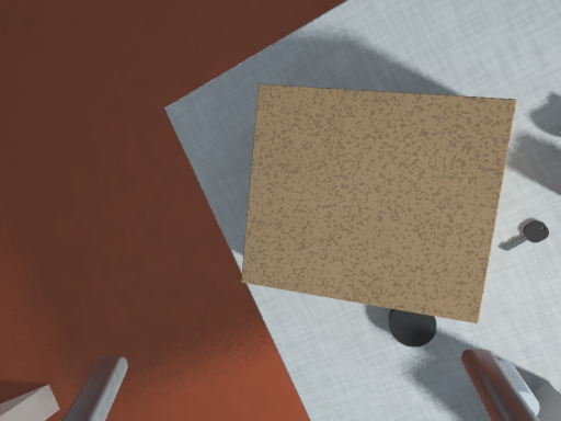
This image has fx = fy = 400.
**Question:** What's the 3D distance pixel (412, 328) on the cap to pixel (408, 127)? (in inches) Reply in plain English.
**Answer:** The distance is about 8.5 inches.

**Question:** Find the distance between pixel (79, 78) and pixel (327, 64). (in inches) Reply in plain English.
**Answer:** About 57.2 inches, straight-line.

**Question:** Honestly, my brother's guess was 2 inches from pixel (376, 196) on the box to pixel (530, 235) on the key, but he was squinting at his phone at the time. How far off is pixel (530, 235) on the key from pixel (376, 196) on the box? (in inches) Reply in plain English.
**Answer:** It comes to 6.8 inches.

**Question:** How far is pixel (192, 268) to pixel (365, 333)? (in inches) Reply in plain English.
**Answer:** 46.2 inches

